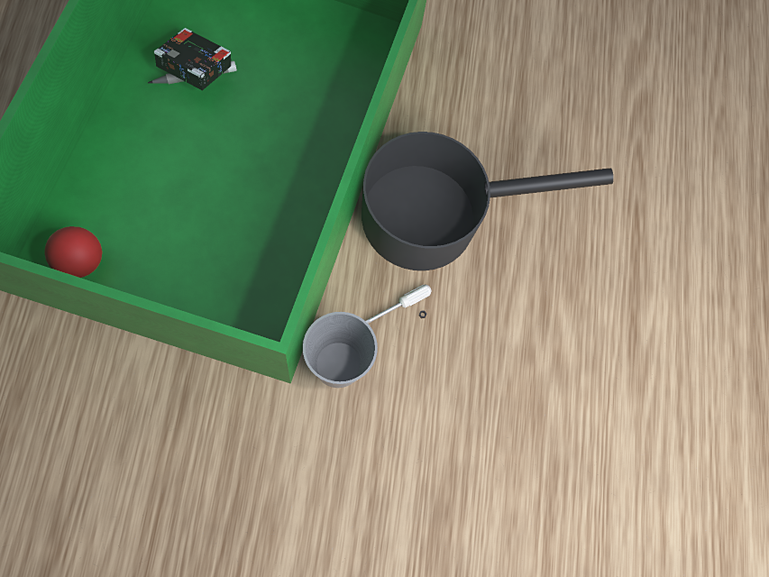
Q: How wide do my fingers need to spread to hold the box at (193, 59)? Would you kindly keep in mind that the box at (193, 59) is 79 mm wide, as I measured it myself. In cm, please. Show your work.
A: Physical size ≈ 7.9 cm, as given
There's nothing to calculate: the width is 7.9 cm.
